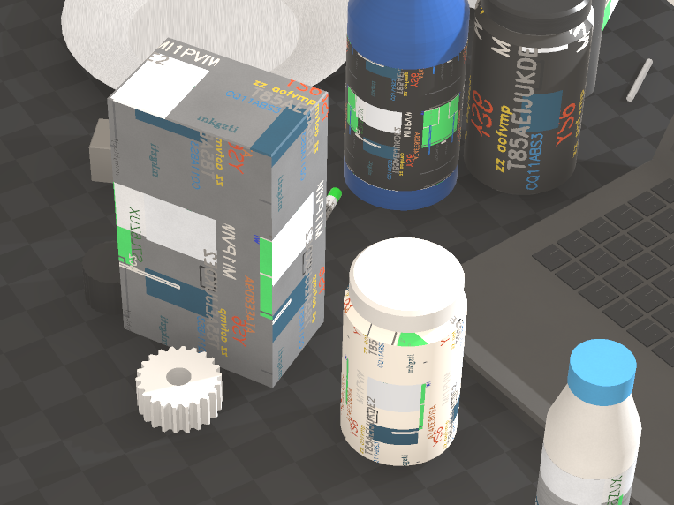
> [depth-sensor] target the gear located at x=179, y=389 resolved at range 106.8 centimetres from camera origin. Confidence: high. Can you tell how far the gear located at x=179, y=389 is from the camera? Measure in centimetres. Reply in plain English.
The gear located at x=179, y=389 has a depth from the camera of 106.8 centimetres.
